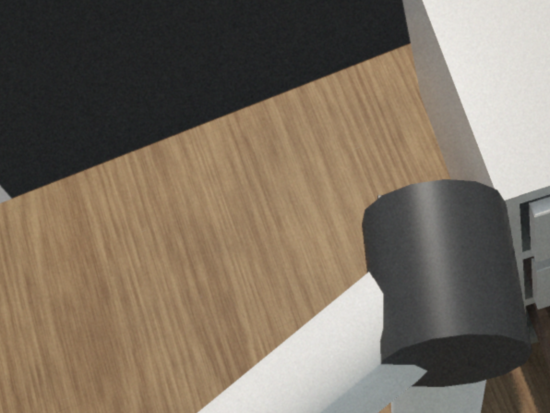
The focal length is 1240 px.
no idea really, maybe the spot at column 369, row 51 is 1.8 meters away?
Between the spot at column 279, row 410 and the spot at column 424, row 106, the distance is 0.707 meters.
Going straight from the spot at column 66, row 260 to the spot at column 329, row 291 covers 0.272 meters.
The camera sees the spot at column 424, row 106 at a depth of 1.239 meters.
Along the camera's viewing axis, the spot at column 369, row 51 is 1.848 meters out.
